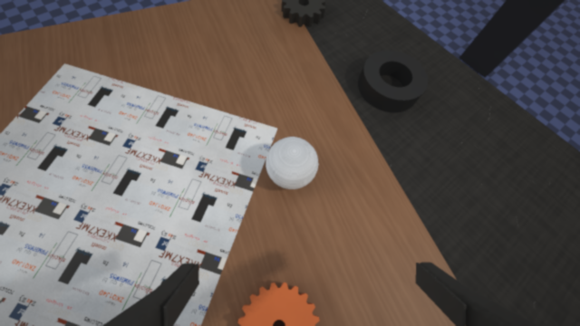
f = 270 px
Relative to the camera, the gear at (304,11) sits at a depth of 295 millimetres.
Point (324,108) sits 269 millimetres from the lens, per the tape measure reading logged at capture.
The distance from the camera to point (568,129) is 1160 millimetres.
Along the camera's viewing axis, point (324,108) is 269 millimetres out.
